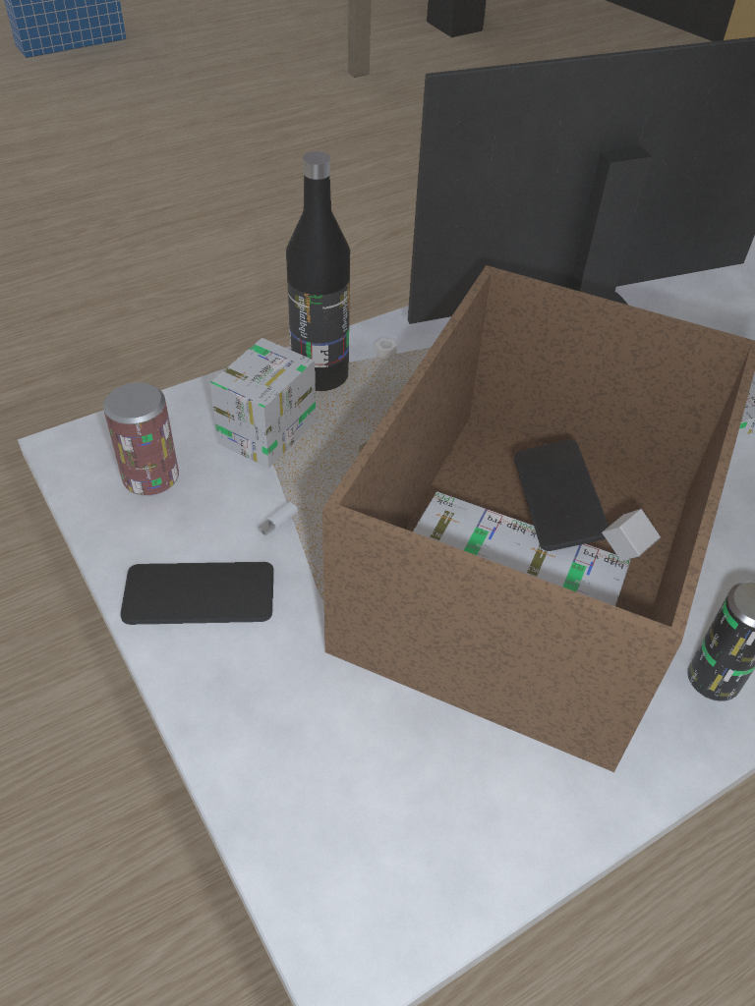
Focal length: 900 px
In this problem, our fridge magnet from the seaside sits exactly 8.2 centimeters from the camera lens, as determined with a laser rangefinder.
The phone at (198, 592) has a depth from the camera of 94.5 centimeters.
